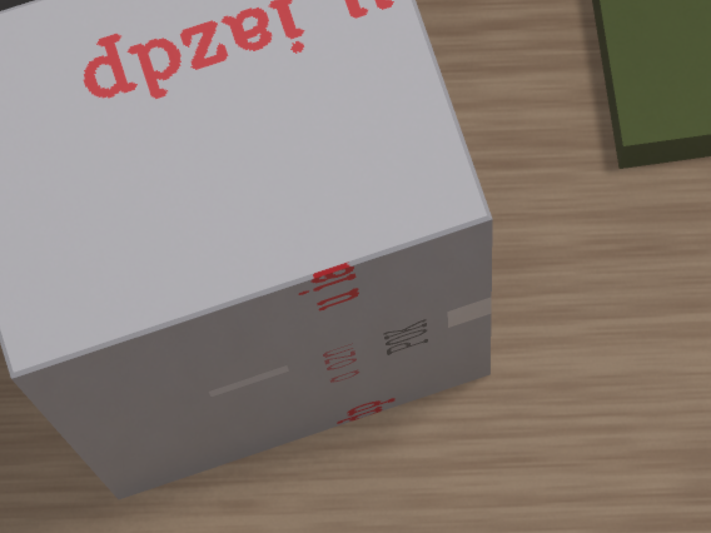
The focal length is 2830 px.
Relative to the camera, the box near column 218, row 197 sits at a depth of 53 centimetres.
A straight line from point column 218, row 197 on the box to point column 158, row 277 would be 2 centimetres long.
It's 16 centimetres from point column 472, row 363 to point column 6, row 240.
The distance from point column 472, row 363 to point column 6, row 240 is 16 centimetres.
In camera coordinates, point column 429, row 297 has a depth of 57 centimetres.
